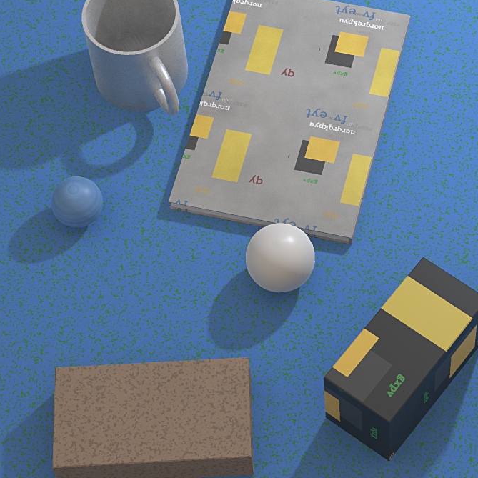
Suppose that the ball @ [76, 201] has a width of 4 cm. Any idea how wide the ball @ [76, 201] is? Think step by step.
Real span = 4.0 cm (from the question)
Answer: 4.0 cm
